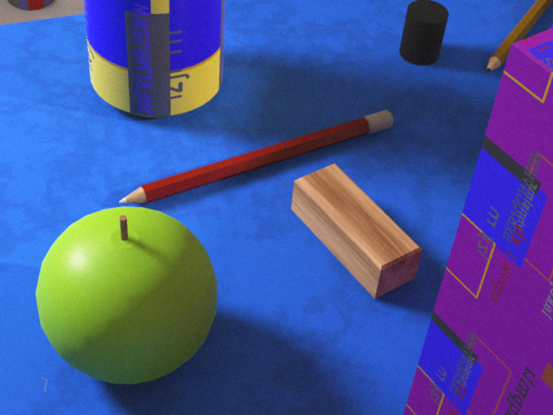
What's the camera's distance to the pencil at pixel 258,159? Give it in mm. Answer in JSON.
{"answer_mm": 452}
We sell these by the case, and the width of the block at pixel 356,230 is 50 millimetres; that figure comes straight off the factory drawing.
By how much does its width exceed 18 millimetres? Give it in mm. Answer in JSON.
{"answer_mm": 32}
